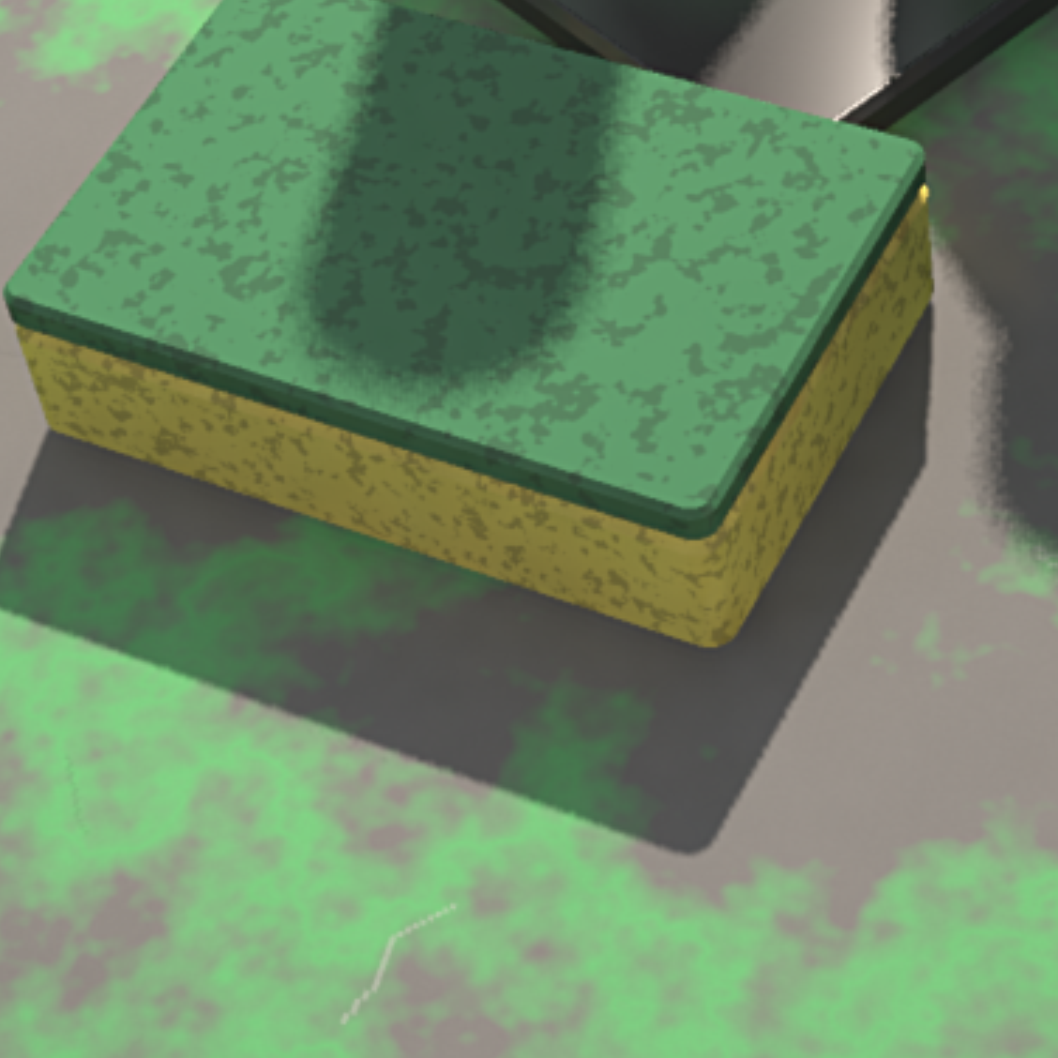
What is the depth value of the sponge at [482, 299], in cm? 48.7
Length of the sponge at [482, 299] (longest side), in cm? 10.8
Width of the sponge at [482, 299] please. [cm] 7.2
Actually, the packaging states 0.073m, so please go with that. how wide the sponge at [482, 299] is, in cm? 7.3
